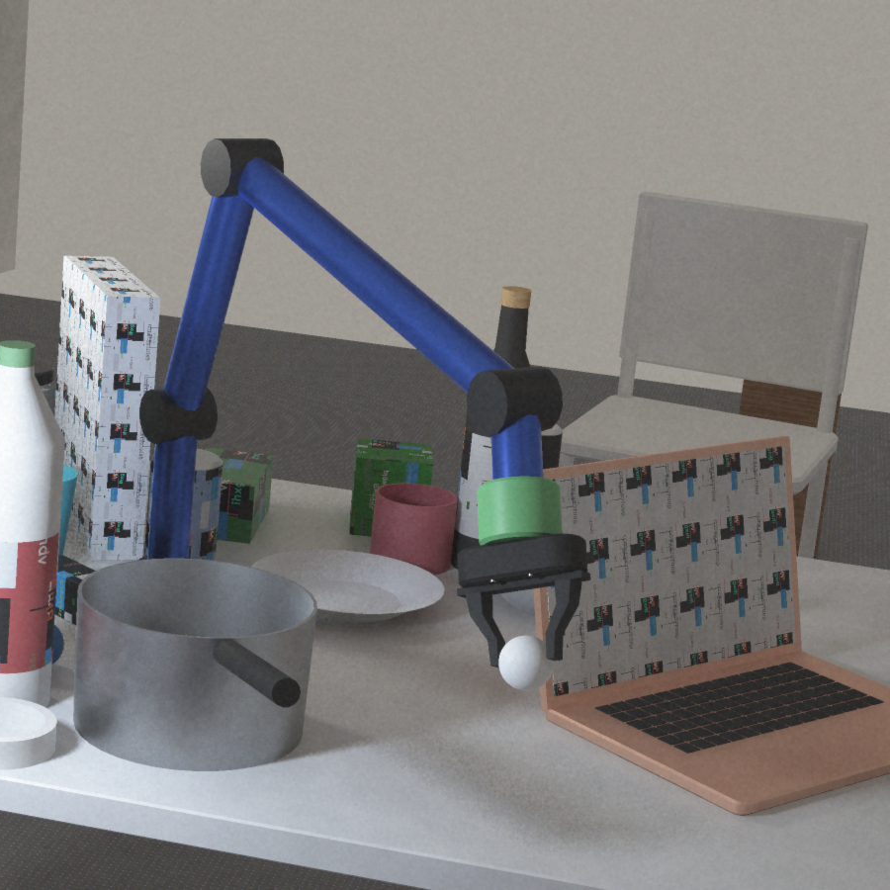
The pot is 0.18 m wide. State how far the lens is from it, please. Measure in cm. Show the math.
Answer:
Real size = 18.0 cm (as stated)
Edges: (76, 660), (310, 669)
Size in pixels = √((310 − 76)² + (669 − 660)²) = 234 px
Focal length ≈ 2260 px
Depth = focal length × real size / size in pixels = 2260 × 18.0 / 234 = 173.8 cm
